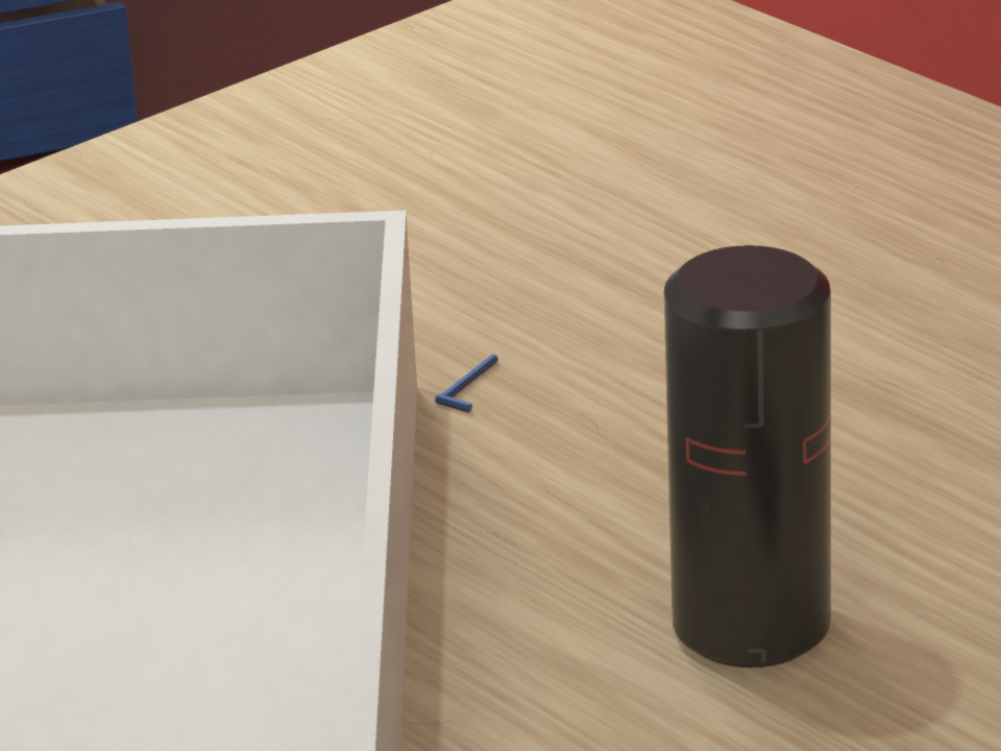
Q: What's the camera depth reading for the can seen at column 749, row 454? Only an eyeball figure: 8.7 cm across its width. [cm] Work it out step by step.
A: True size ≈ 5.2 cm
Opposite edges: (668, 456), (830, 456)
Size in the image = 830 - 668 = 162 px
Focal length ≈ 3640 px
Distance from the camera = focal length · true size / size in the image = 3640 · 5.2 / 162 = 116.8 cm
